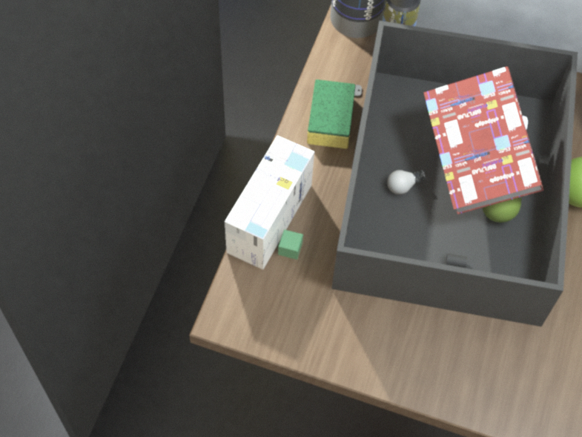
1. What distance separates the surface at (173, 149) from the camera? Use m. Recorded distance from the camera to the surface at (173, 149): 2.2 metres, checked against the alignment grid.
2.2 metres.
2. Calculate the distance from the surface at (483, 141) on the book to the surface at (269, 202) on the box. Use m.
0.31 metres.
